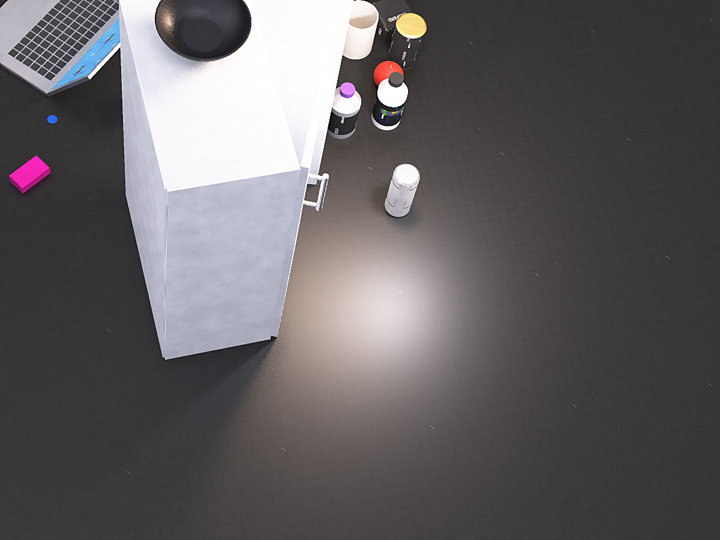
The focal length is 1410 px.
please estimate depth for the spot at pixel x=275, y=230 2.34 m
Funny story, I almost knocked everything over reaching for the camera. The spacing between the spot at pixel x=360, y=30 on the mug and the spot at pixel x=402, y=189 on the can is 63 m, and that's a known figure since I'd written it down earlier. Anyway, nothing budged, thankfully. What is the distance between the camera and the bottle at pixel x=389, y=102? 2.91 m
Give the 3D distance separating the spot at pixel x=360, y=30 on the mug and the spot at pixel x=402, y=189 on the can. I think there's been a mix-up: it looks like 0.4 m, not 63 m.
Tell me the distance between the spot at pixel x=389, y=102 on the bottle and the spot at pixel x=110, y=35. 0.6 m
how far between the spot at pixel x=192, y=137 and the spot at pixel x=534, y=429 0.97 m
